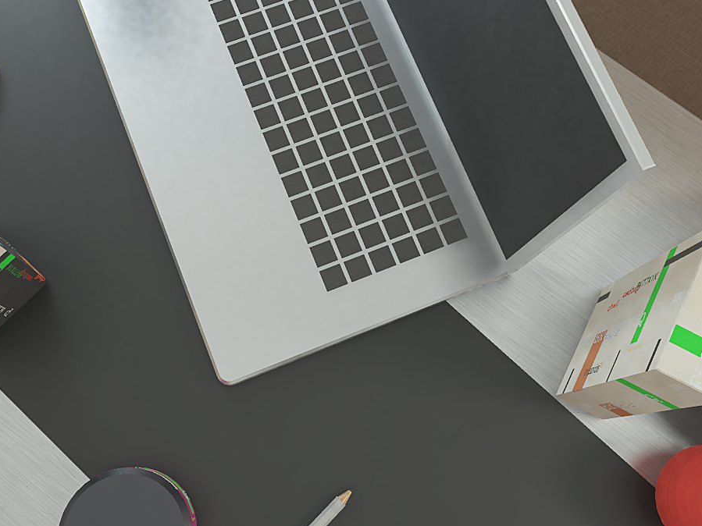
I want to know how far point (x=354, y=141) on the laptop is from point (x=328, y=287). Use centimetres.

about 11.4 cm

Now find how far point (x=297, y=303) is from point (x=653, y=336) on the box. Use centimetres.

about 24.4 cm

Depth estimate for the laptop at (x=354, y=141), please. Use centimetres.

about 62.4 cm

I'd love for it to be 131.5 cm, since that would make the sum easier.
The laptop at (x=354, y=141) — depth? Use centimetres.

about 62.4 cm

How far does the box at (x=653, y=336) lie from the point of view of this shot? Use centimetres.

about 46.2 cm

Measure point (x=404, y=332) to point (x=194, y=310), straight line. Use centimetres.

about 15.1 cm

